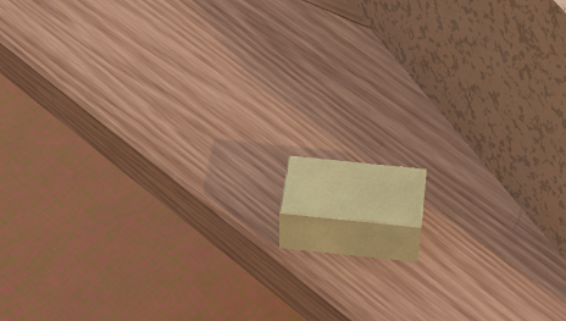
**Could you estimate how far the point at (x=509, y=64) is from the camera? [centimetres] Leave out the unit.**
61.9

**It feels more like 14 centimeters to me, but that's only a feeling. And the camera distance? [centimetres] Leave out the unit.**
61.9

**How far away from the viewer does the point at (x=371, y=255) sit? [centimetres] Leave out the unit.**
64.3

